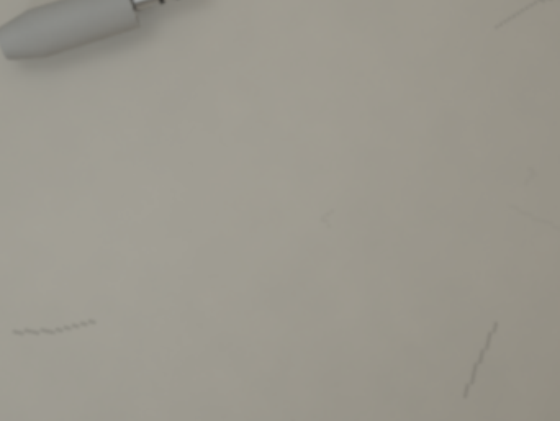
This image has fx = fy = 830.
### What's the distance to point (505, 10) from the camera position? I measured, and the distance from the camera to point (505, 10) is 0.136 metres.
0.136 metres.

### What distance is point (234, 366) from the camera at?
The camera is 0.131 metres from point (234, 366).

